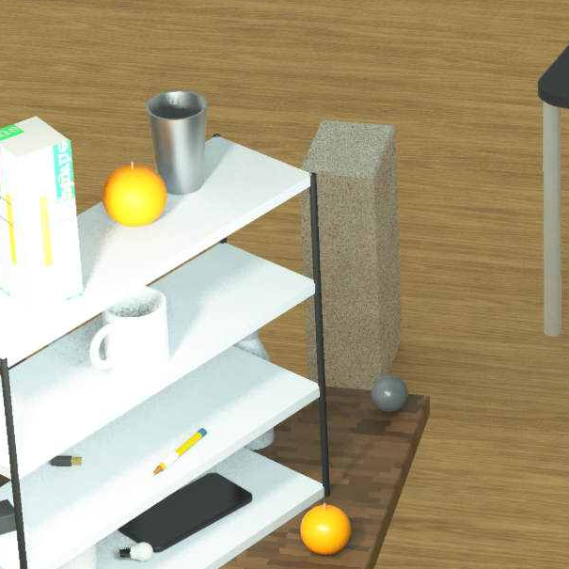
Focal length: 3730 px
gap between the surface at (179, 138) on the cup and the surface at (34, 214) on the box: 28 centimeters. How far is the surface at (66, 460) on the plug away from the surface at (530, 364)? 184 centimeters.
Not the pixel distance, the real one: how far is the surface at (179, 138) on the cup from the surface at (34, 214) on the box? 28 centimeters.
